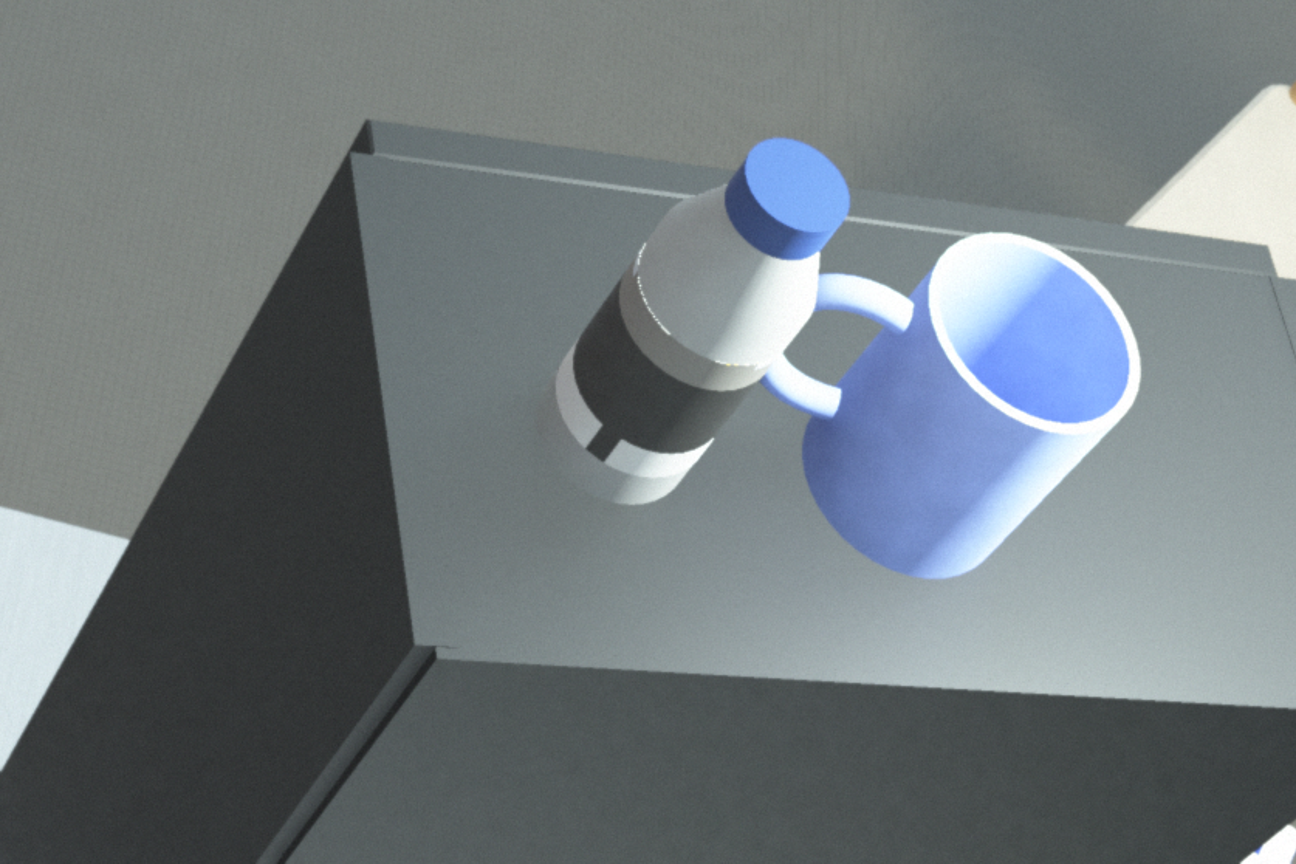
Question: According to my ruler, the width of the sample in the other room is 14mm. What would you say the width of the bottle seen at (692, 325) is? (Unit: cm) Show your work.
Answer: Depth ≈ 83.0 cm
Opposite edges: (628, 267), (767, 371)
Apparent size = sqrt((767 - 628)^2 + (371 - 267)^2) = 174 px
Focal length ≈ 3100 px
Real size = depth * apparent size / focal length = 83.0 * 174 / 3100 = 4.7 cm
